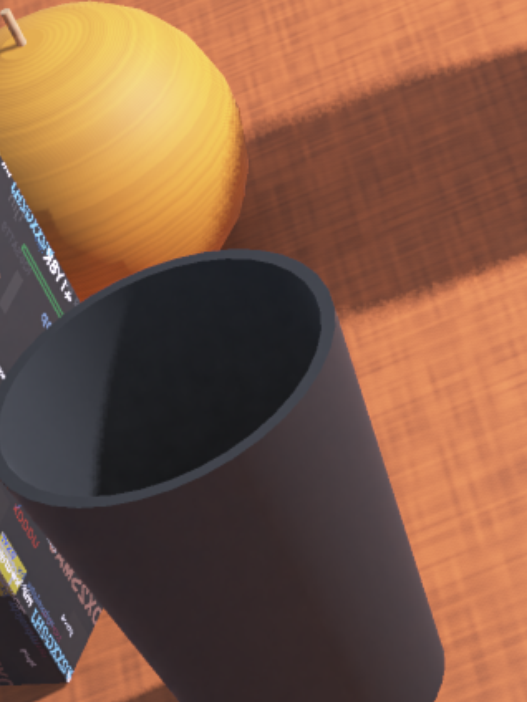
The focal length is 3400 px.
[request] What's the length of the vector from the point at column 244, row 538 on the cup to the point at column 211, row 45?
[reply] About 12.9 inches
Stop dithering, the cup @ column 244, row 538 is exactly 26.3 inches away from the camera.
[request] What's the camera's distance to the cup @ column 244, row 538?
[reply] 26.3 inches
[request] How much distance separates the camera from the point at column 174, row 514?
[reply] About 26 inches
